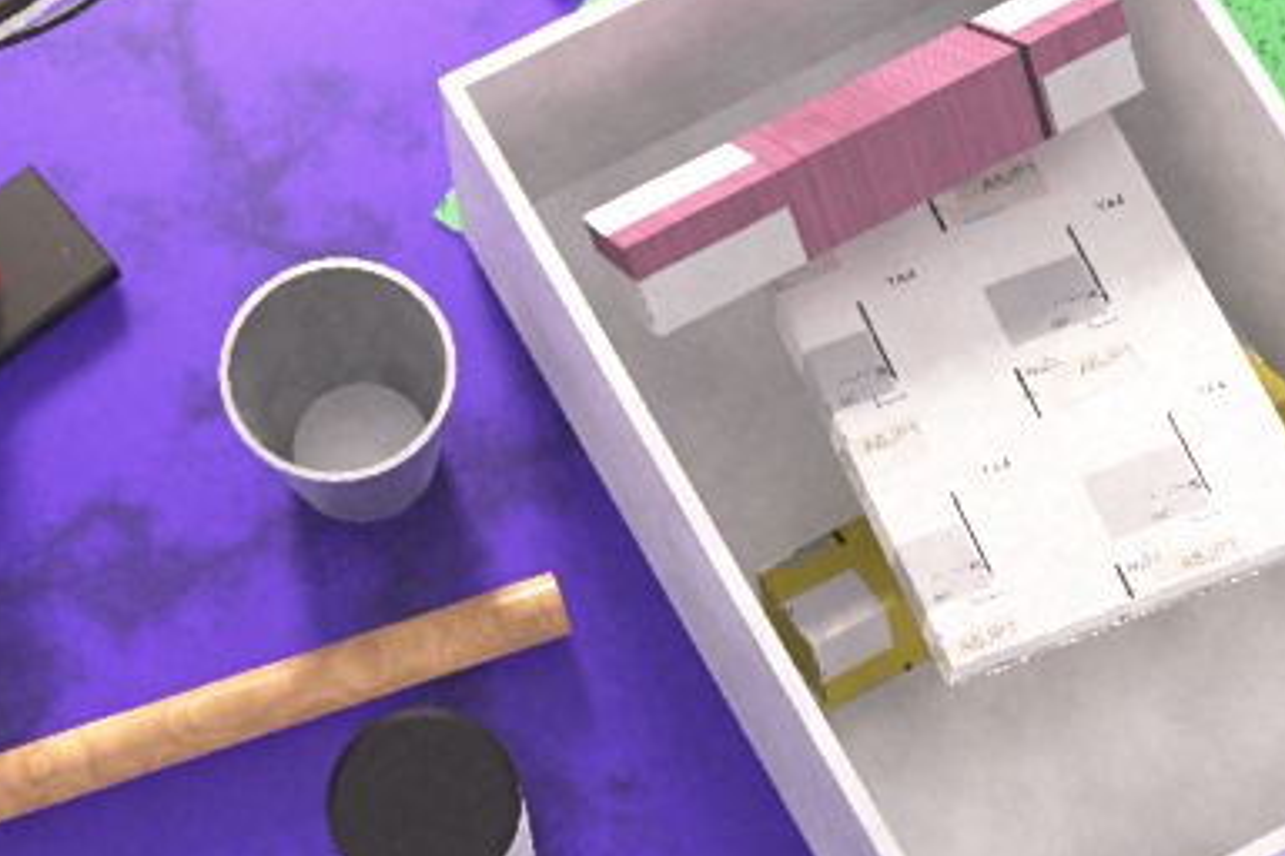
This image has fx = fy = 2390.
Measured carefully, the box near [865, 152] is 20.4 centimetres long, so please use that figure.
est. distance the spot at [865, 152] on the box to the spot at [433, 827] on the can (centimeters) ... 28.3
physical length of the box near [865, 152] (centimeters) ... 20.4
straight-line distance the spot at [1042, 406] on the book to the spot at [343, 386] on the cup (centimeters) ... 28
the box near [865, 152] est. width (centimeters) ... 5.1
